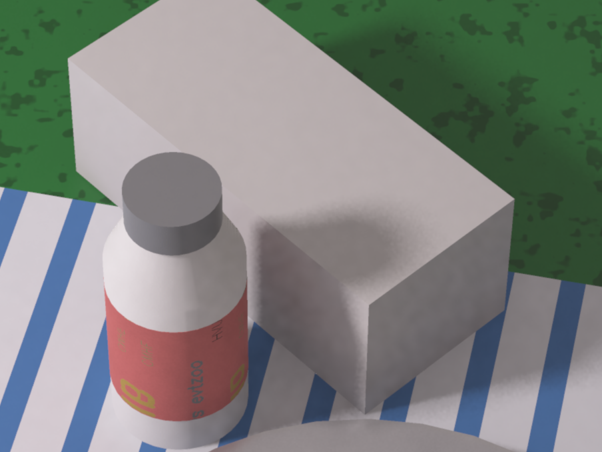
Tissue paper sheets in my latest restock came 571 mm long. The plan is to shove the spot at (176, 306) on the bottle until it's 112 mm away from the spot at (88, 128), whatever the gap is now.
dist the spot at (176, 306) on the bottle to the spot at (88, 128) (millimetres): 124
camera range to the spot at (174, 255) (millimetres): 886
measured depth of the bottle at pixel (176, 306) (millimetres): 893
